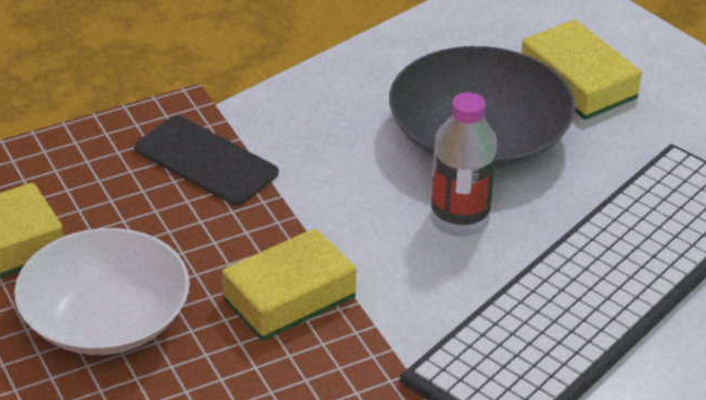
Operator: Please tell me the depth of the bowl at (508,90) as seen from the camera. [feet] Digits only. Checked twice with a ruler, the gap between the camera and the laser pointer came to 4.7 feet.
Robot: 6.2
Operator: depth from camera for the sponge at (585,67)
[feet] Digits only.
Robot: 6.2
